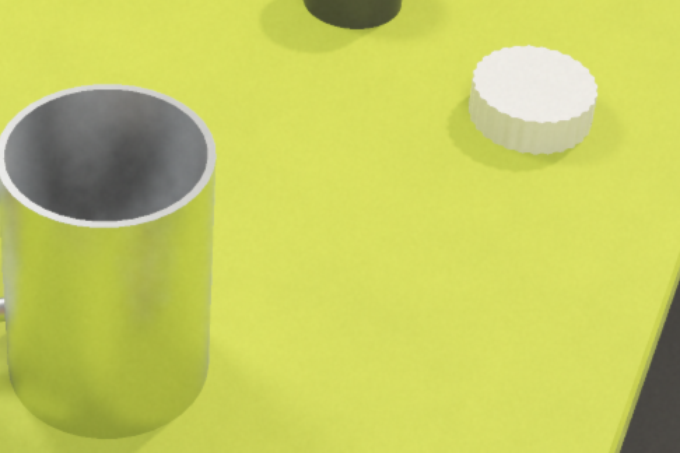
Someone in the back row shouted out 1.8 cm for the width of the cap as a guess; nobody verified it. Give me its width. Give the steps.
Distance ≈ 85.5 cm
Edges: (470, 91), (594, 108)
Size in the image = √((594 - 470)² + (108 - 91)²) = 125 px
Focal length ≈ 1820 px
Real size = distance × size in the image / focal length = 85.5 × 125 / 1820 = 5.9 cm
